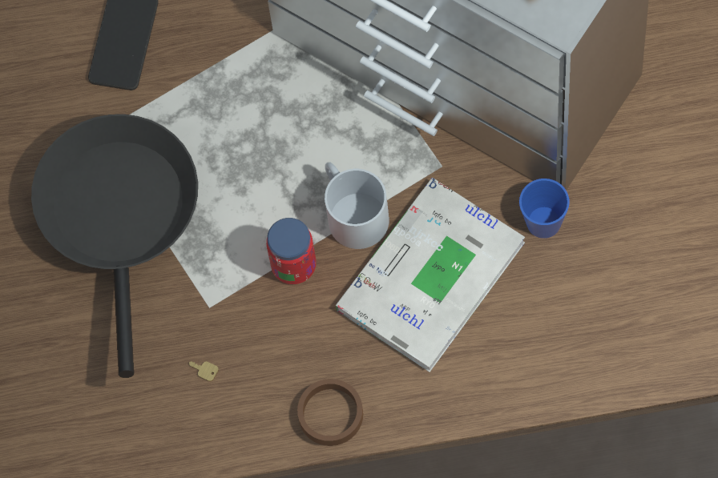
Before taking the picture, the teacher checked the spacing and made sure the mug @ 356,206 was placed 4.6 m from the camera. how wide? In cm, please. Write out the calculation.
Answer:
Distance from the camera ≈ 460.0 cm (as stated)
Endpoints: (325, 205), (387, 205)
Apparent size = 387 - 325 = 62 px
Focal length ≈ 3050 px
Real size = distance from the camera · apparent size / focal length = 460.0 · 62 / 3050 = 9.4 cm
